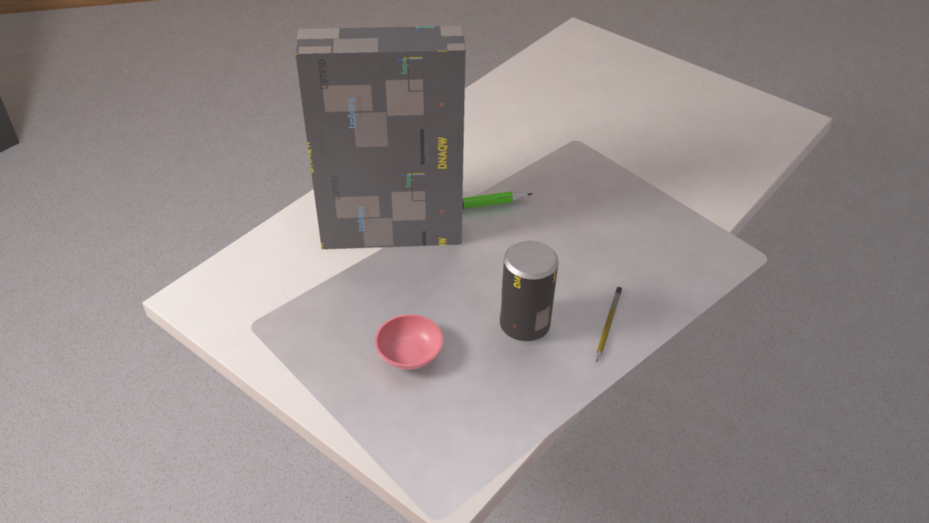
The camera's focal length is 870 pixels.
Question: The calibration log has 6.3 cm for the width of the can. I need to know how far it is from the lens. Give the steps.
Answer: Actual size = 6.3 cm (your figure)
Opposite edges: (502, 289), (554, 293)
Size in pixels = sqrt((554 - 502)**2 + (293 - 289)**2) = 52 px
Depth = focal length * actual size / size in pixels = 870 * 6.3 / 52 = 105.4 cm
